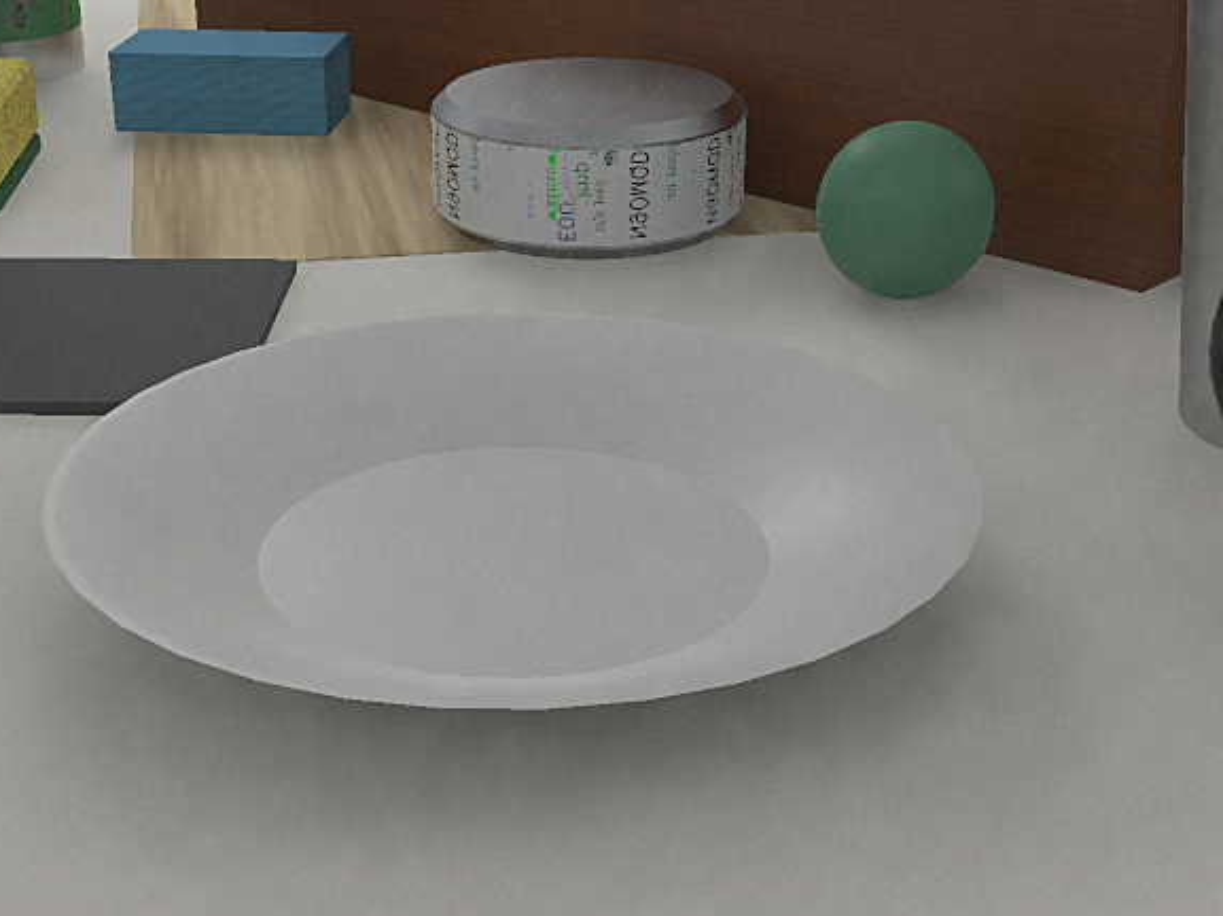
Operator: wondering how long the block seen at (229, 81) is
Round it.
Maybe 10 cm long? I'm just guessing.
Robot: My estimate is 7 cm.
